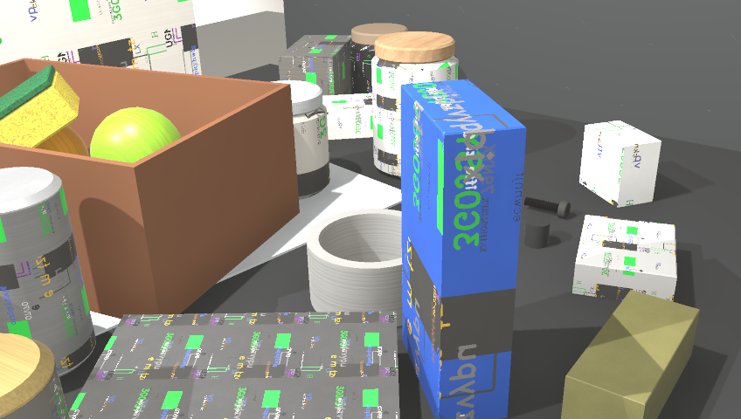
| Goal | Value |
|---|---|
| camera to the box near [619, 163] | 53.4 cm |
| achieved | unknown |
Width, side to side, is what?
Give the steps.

Distance from the camera ≈ 69.1 cm
Edge pixels: (581, 159), (656, 168)
Apparent span = √((656 − 581)² + (168 − 159)²) = 76 px
Focal length ≈ 750 px
Real span = distance from the camera × apparent span / focal length = 69.1 × 76 / 750 = 7.0 cm
